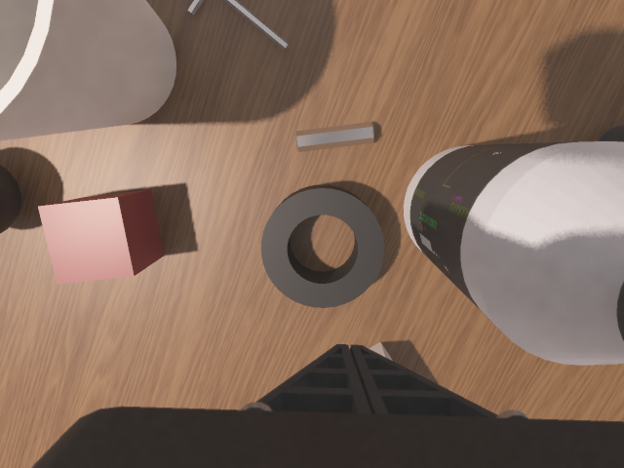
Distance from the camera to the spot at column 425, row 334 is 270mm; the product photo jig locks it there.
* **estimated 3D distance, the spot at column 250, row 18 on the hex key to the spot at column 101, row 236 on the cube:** 145mm
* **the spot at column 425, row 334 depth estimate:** 270mm
